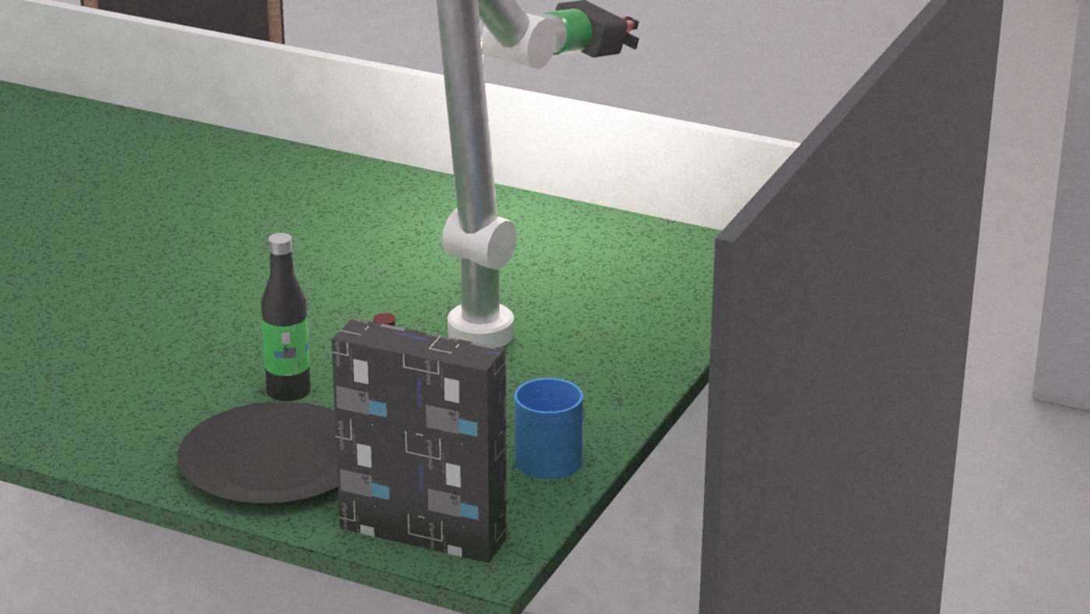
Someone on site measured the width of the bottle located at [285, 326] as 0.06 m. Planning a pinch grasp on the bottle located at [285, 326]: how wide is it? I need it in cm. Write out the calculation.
Physical size = 6.0 cm (your figure)
So the width is 6.0 cm.
